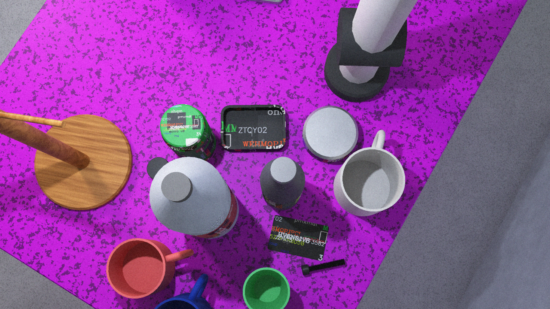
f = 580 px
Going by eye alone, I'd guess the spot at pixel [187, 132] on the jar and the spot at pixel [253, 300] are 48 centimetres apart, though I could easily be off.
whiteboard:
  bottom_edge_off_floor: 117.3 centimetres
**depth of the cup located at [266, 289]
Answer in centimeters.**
Roughly 86.6 centimetres.

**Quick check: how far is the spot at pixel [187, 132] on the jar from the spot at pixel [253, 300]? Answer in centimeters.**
Roughly 26.1 centimetres.

